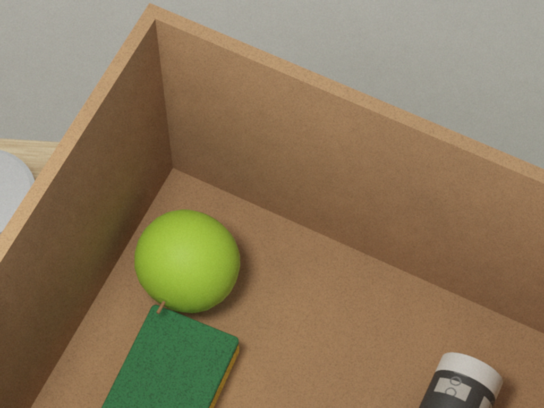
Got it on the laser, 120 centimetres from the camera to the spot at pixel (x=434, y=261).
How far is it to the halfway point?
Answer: 60 centimetres
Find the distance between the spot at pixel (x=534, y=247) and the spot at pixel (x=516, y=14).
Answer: Around 71.7 centimetres
